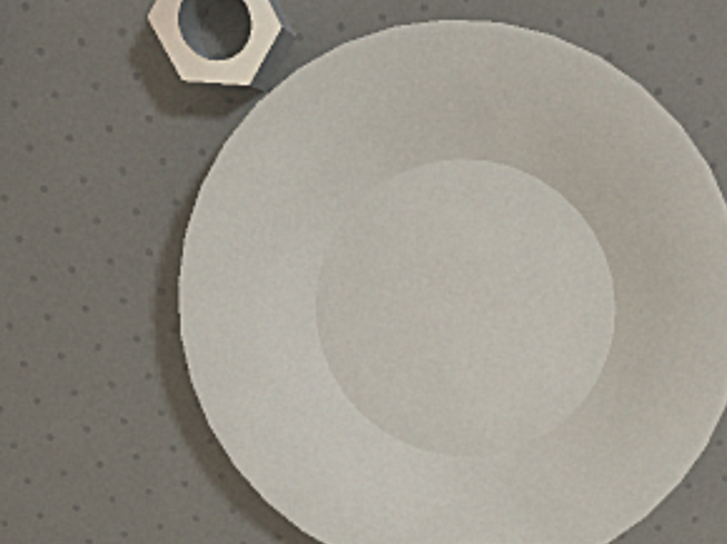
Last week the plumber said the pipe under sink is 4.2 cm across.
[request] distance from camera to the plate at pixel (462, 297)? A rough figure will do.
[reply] around 26 cm
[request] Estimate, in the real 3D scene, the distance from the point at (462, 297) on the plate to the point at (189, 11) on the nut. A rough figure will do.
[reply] around 11 cm
